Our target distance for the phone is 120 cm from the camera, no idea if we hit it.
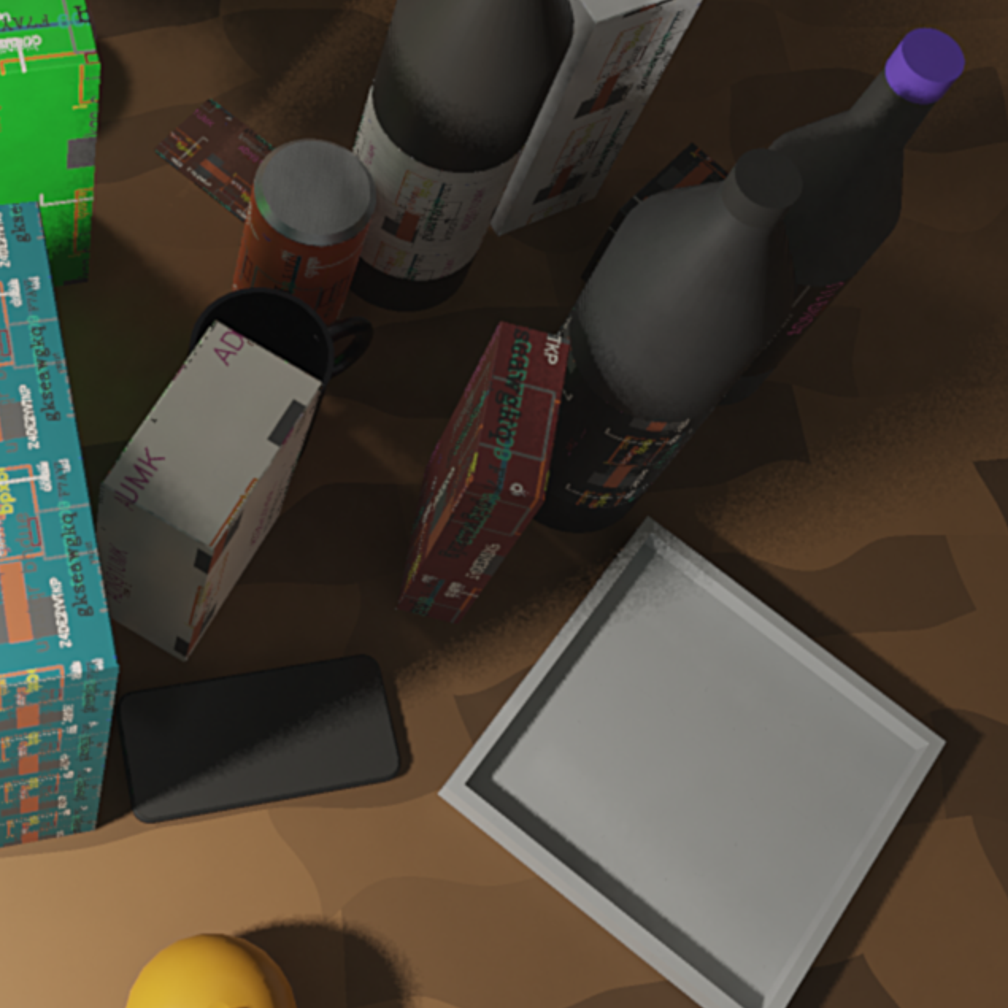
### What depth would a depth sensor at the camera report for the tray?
96 cm.

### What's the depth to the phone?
92 cm.

